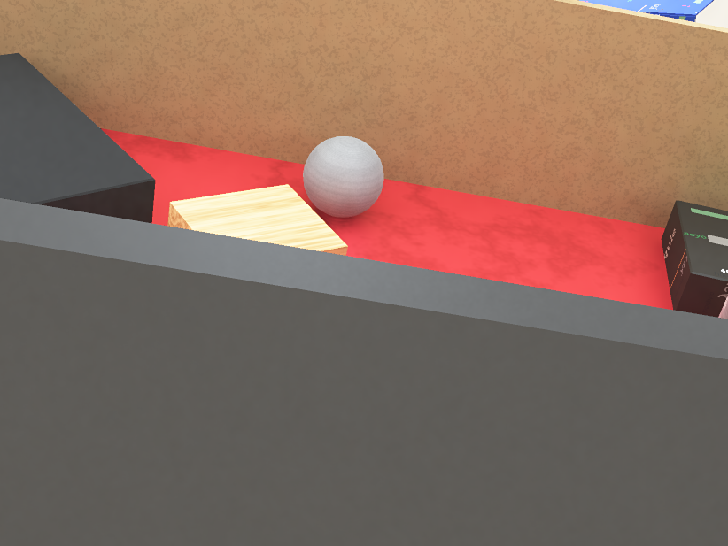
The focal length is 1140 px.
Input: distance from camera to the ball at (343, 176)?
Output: roughly 581 millimeters
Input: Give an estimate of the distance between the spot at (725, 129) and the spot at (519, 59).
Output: roughly 122 millimeters
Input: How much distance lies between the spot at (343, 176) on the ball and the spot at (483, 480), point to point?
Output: roughly 276 millimeters
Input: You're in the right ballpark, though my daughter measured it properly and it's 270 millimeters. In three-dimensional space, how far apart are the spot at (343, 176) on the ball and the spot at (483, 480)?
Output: 270 millimeters
